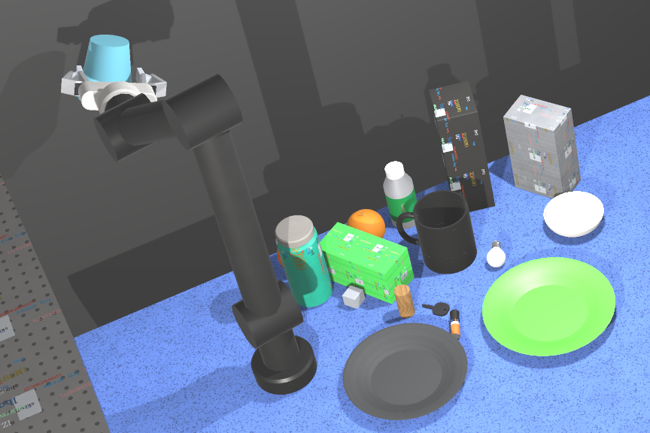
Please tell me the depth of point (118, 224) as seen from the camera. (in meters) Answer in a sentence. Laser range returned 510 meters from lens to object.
510 meters can't be right. It looks like about 3.24 meters.
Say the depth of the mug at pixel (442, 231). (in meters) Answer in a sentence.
I'd say 2.76 meters.
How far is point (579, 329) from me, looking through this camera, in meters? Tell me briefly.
Roughly 2.68 meters.
